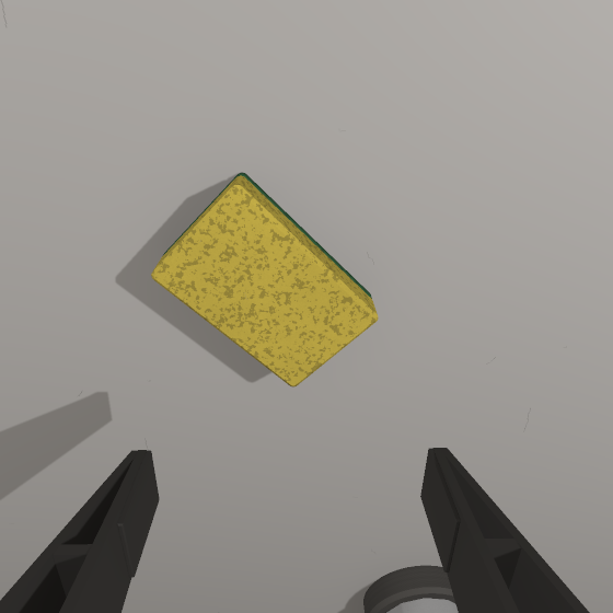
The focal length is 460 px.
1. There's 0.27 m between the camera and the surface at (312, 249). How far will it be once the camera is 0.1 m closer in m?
0.17 m.
